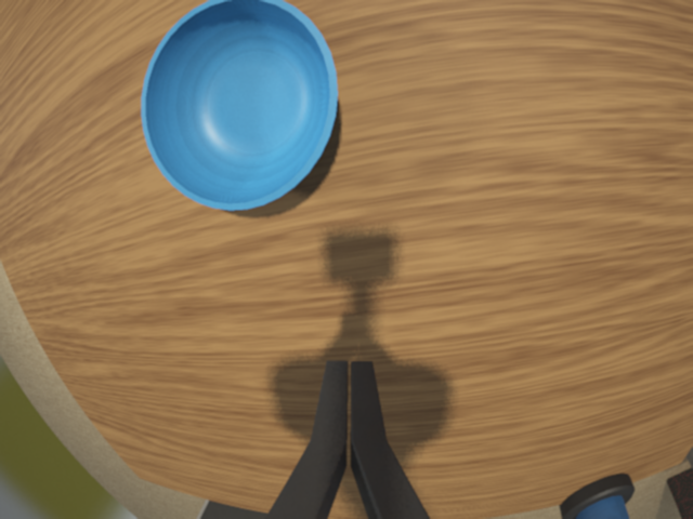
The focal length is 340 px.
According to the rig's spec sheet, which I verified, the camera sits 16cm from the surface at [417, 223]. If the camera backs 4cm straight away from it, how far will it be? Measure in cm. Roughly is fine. 20cm.
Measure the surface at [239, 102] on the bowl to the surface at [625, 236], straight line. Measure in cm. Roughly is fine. 21cm.
